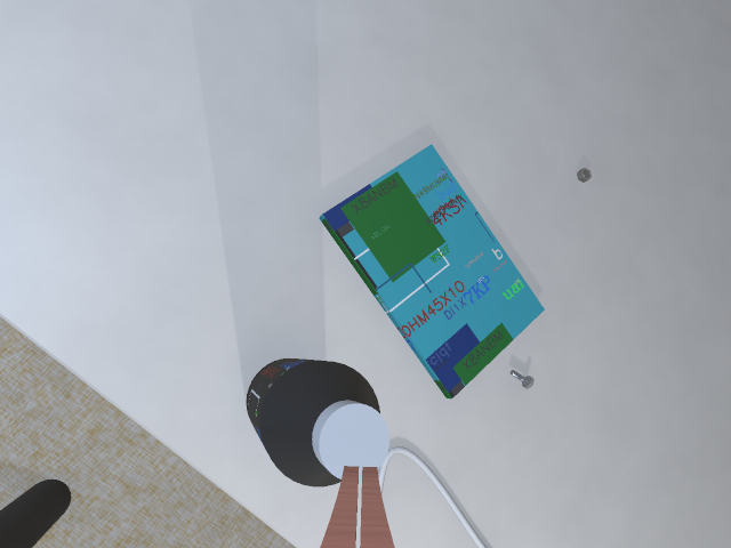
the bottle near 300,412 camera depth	20.1 centimetres
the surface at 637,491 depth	43.3 centimetres
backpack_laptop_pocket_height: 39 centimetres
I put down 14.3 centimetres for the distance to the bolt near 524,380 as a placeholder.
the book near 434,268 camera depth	38.9 centimetres
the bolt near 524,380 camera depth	40.3 centimetres
